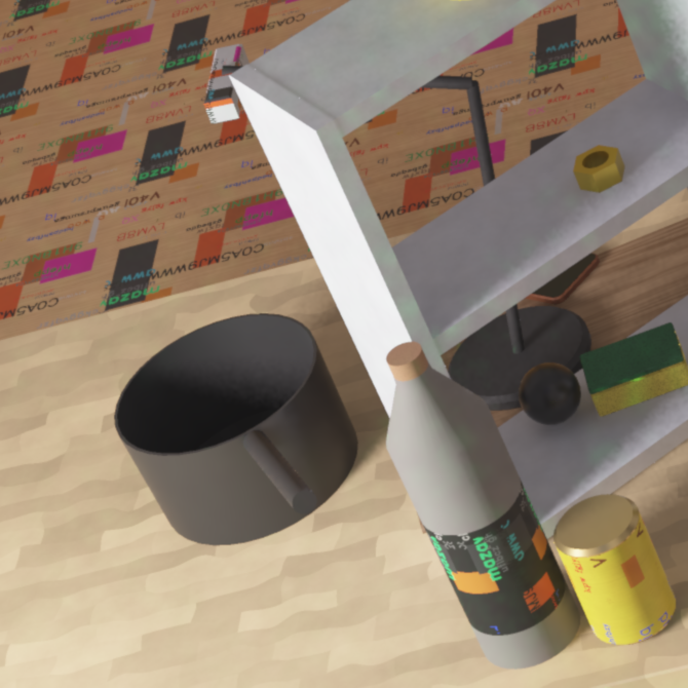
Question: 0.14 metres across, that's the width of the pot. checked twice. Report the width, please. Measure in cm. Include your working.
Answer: True size = 14.0 cm, as given
There's nothing to calculate: the width is 14.0 cm.
